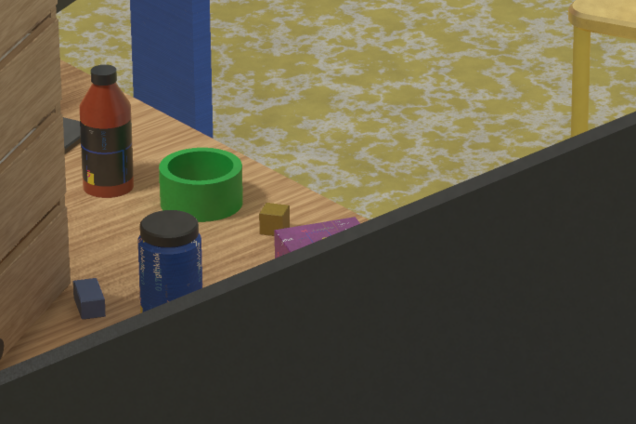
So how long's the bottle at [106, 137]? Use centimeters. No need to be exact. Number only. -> 16
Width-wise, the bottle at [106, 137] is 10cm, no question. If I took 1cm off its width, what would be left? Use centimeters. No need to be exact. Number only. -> 9
